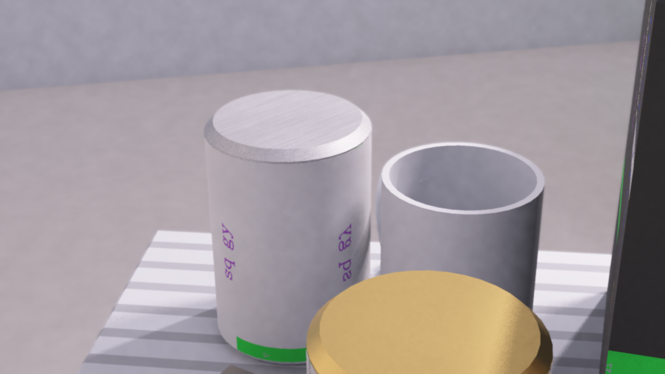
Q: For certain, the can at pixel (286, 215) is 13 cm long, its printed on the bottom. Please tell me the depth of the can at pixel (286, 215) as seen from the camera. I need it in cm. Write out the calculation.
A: Physical span ≈ 13.0 cm, as given
Endpoints: (287, 90), (287, 365)
Span in the image = 365 − 90 = 275 px
Focal length ≈ 1030 px
Depth = focal length × physical span ÷ span in the image = 1030 × 13.0 ÷ 275 = 48.7 cm
